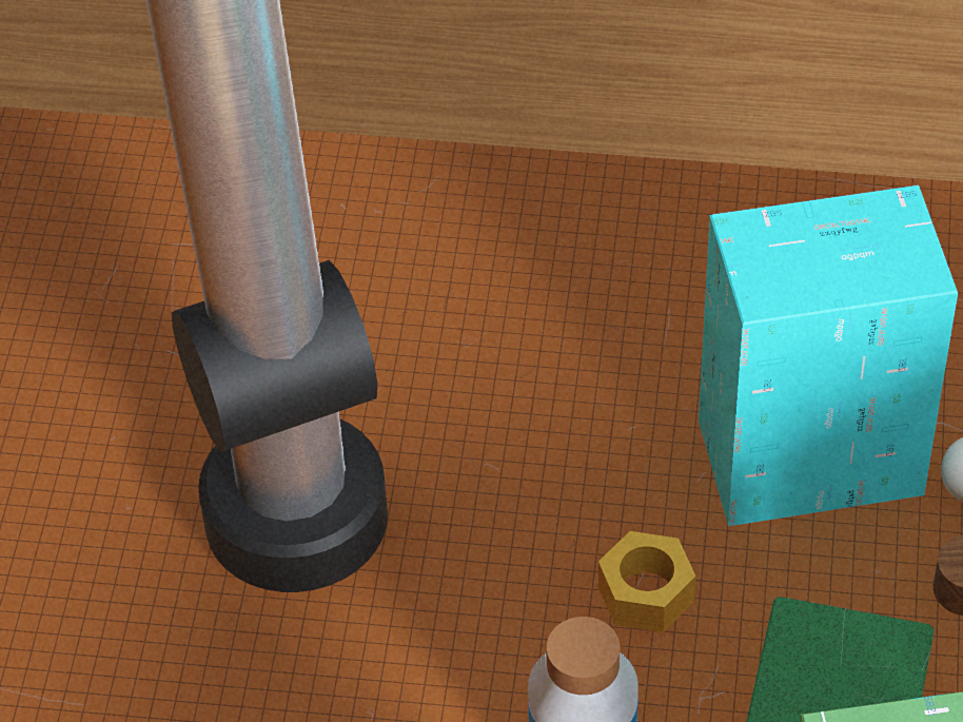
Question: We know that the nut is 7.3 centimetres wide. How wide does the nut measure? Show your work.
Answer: Actual size ~ 7.3 cm (from the question)
Answer: 7.3 cm
